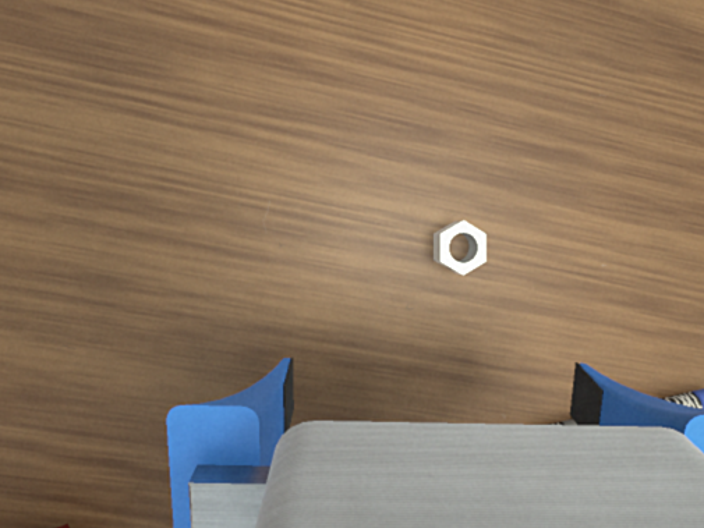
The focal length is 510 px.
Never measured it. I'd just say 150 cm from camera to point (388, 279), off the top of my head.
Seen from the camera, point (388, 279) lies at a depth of 17.8 cm.
